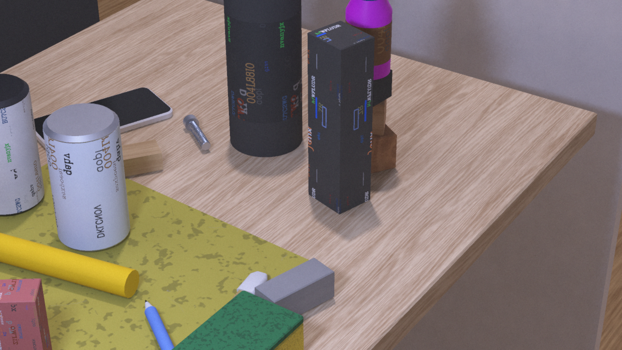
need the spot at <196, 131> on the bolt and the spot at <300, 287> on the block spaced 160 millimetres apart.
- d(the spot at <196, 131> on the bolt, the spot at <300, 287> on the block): 309 millimetres
